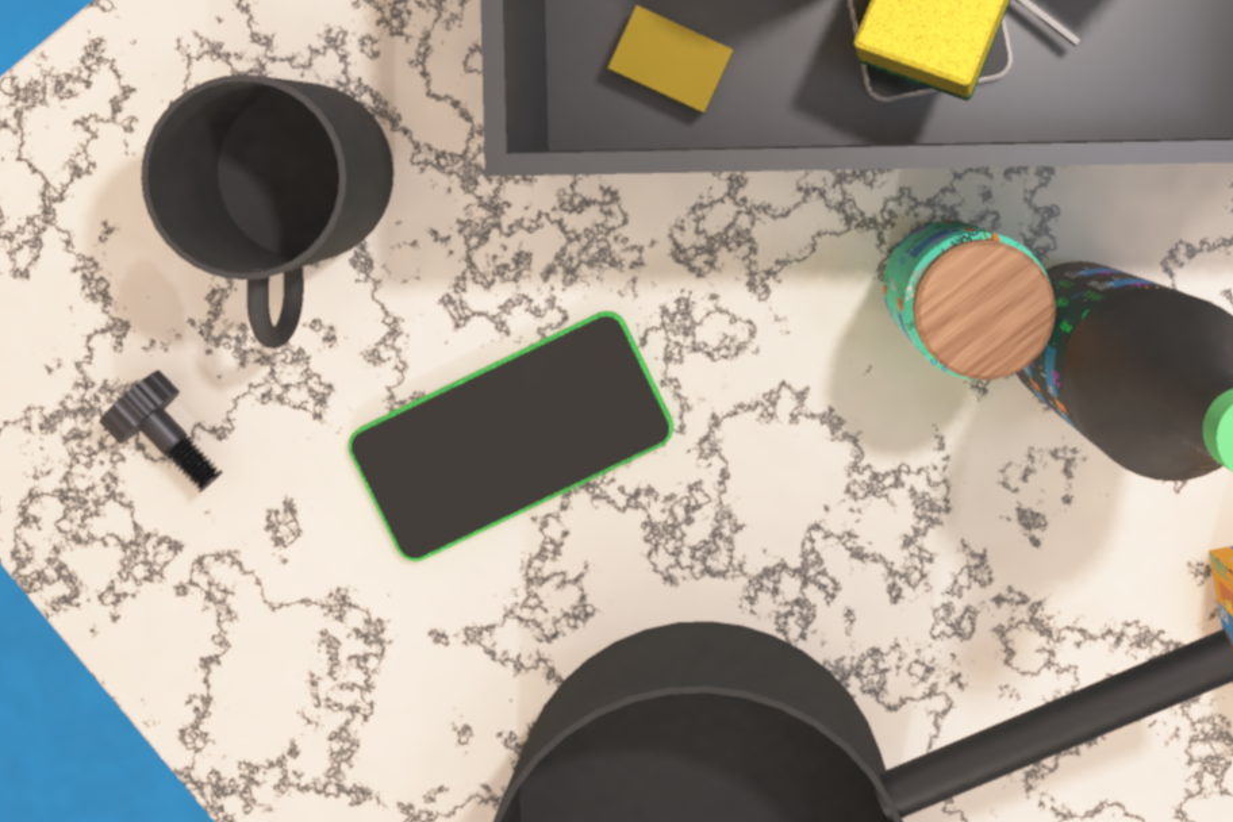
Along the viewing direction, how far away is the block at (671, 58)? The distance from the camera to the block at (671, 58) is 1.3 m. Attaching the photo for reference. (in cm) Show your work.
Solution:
Depth: about 130.0 cm (from the question)
Answer: 130.0 cm
